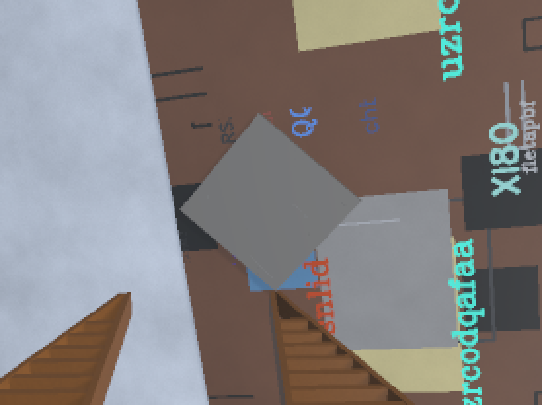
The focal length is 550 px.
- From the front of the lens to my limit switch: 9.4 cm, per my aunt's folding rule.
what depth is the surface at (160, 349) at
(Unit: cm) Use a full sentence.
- Seen from the camera, the surface at (160, 349) lies at a depth of 33.8 centimeters.
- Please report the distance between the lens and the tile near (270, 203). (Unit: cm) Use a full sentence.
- The z-distance from the camera to the tile near (270, 203) is 30 centimeters.
